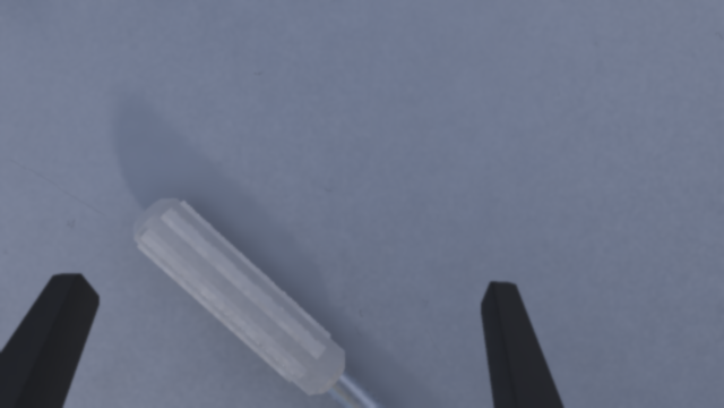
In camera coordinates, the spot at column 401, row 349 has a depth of 0.171 m.
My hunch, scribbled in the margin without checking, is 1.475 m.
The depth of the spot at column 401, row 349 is 0.171 m.
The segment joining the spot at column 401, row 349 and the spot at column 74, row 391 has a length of 0.108 m.
